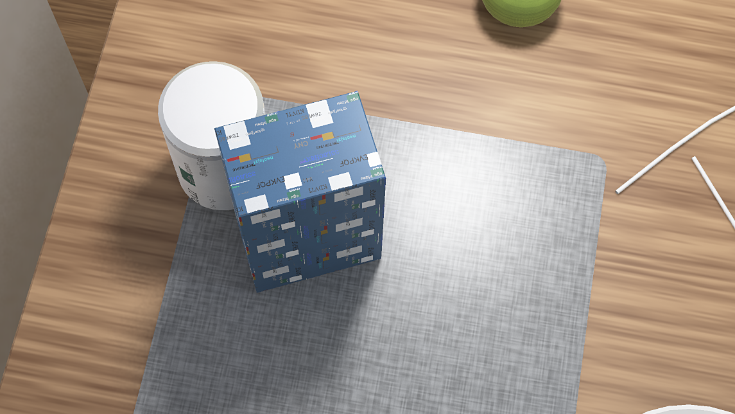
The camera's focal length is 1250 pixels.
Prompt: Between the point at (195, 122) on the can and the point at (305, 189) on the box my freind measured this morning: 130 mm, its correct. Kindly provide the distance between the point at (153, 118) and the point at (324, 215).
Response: About 253 mm.

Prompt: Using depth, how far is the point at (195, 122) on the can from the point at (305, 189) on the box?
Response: 130 mm.

